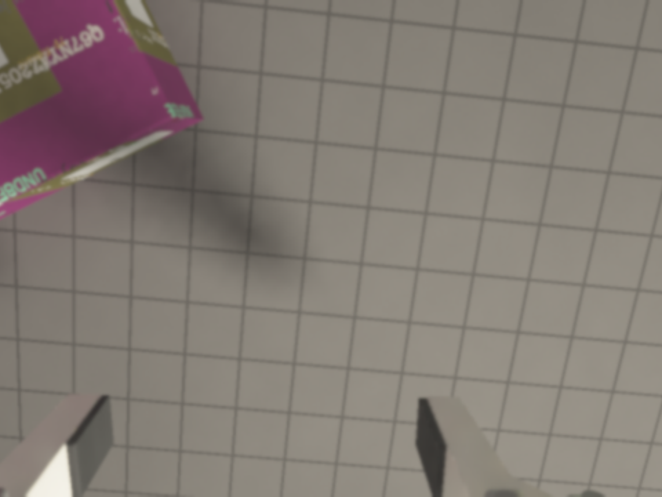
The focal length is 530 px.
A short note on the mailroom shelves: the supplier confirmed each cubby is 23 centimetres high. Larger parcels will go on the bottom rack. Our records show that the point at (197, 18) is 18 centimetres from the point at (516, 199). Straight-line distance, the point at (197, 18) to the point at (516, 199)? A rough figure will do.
18 centimetres.

